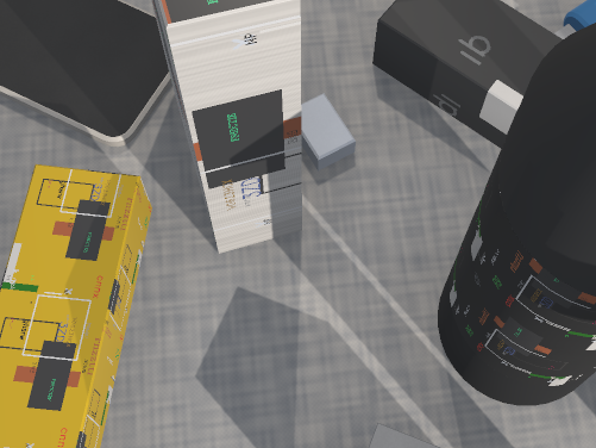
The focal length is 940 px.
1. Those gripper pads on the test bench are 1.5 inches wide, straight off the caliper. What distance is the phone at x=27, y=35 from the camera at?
about 18.6 inches
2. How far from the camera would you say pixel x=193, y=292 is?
about 17 inches
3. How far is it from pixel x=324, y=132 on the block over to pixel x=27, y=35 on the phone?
about 6.1 inches
